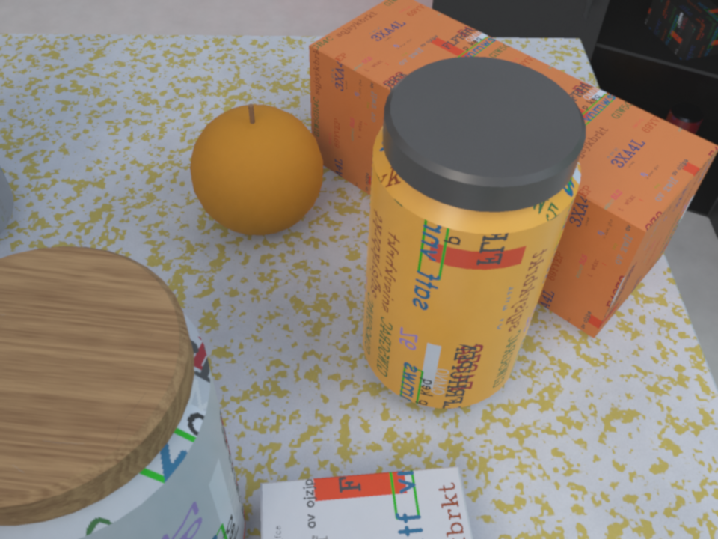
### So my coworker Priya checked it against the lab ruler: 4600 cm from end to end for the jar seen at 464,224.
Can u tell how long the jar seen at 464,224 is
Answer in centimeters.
It looks closer to 14.9 cm, so I'd double-check that 4600 cm.

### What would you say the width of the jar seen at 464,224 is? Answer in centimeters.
6.8 cm

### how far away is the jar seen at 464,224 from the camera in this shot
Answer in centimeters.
23.4 cm

